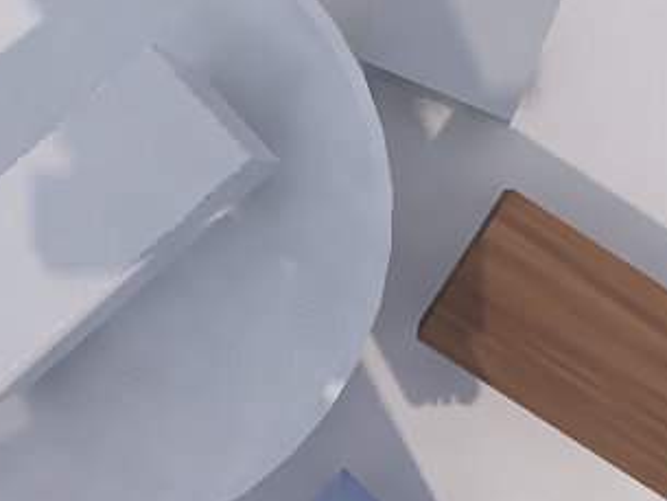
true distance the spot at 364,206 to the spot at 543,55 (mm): 60
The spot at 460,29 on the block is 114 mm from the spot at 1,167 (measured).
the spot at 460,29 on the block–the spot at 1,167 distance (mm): 114
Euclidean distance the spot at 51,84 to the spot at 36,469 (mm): 88
